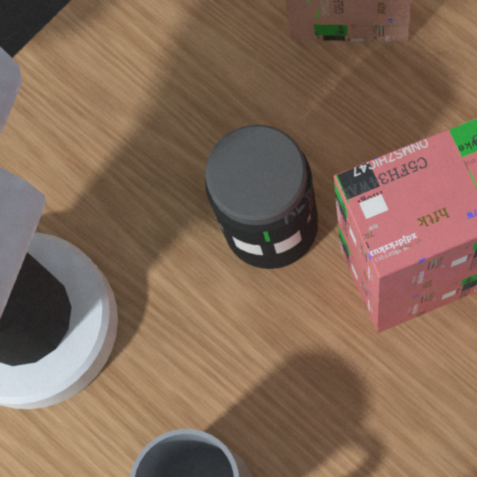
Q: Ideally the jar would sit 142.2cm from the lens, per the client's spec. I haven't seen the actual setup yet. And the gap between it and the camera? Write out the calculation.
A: True span ≈ 6.6 cm
Opposite edges: (216, 217), (311, 175)
Span in pixels = √((311 − 216)² + (217 − 175)²) = 104 px
Focal length ≈ 1140 px
Depth = focal length × true span ÷ span in pixels = 1140 × 6.6 ÷ 104 = 72.3 cm
